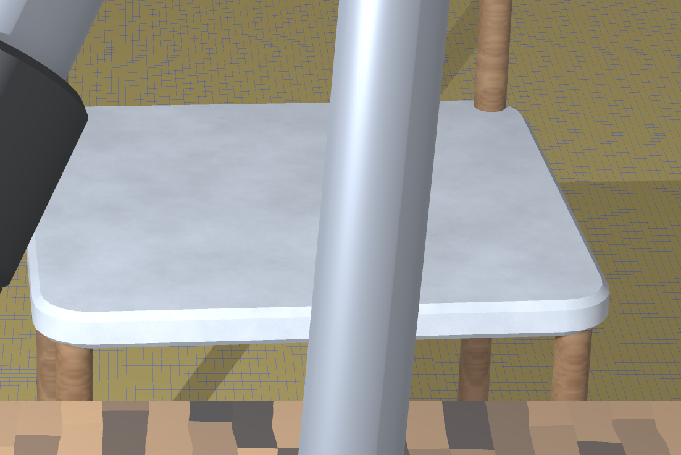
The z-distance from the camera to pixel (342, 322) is 1.206 meters.
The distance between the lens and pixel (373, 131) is 1.181 meters.
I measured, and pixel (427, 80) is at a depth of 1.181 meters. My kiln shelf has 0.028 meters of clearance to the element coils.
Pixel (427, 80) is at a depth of 1.181 meters.
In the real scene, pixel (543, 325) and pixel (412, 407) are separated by 0.542 meters, point to point.
